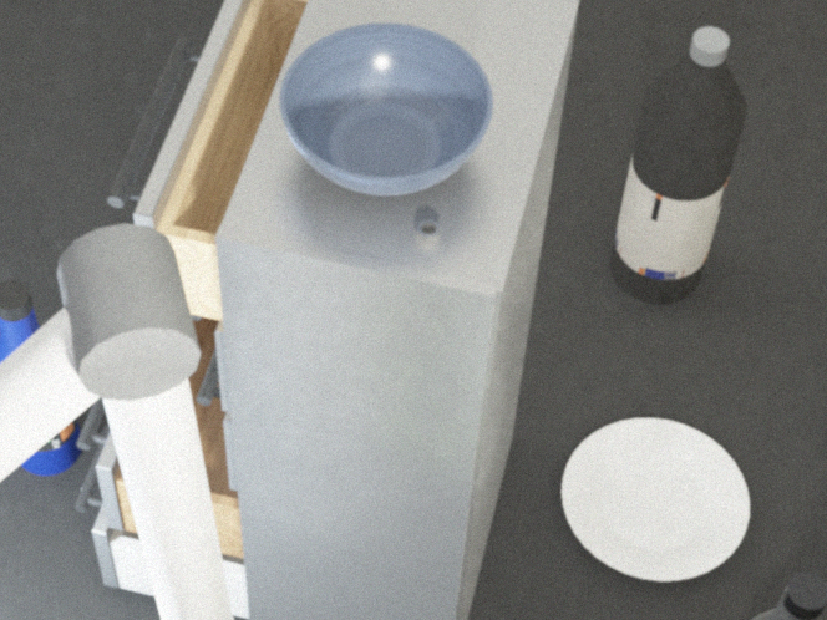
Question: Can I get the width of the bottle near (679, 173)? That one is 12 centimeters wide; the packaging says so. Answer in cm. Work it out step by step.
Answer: Physical size = 12.0 cm (given)
So the width is 12.0 cm.
